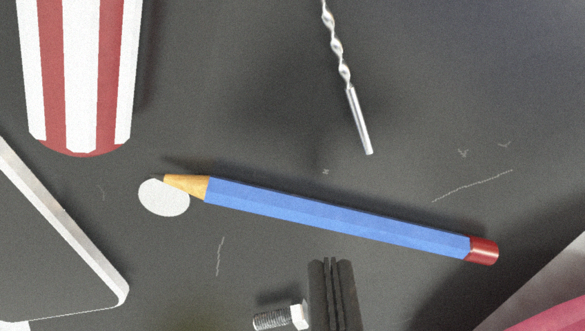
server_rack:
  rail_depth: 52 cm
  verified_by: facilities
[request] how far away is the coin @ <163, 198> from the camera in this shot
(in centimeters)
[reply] 13
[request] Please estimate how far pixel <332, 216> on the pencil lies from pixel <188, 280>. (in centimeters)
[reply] 8.1
